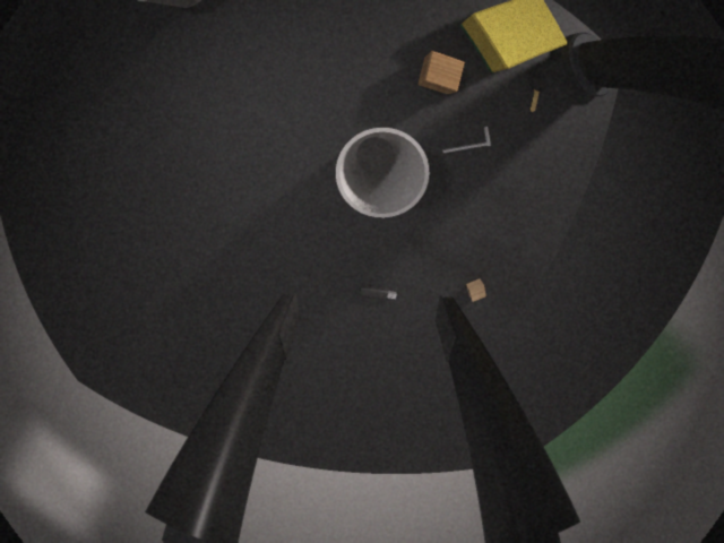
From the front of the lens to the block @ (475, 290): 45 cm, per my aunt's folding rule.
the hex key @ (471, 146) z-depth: 34 cm
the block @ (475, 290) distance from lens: 45 cm
